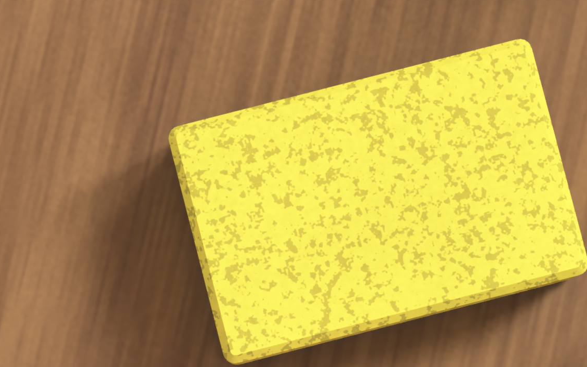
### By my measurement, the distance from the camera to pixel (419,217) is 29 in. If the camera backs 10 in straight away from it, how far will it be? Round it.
That comes to 39 in.

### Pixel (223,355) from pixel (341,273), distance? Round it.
2 in

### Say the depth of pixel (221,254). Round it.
29 in from the camera.

